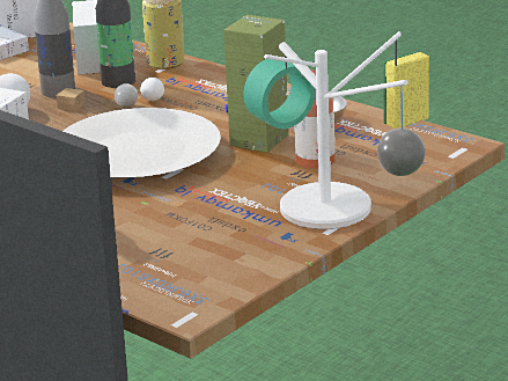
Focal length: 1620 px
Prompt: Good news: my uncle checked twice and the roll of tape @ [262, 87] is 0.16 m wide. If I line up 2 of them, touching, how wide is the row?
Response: 0.32 m

